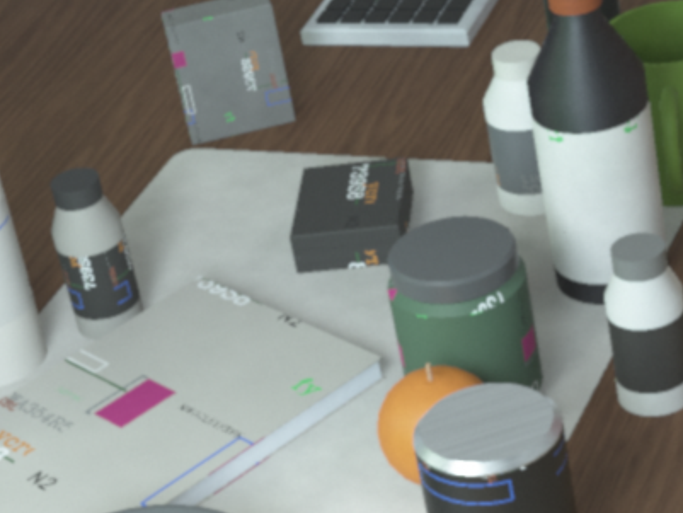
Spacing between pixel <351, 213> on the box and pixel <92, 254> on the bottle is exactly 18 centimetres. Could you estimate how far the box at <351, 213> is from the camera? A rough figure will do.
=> About 169 centimetres.
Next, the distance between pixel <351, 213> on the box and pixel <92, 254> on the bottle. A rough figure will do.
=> 18 centimetres.
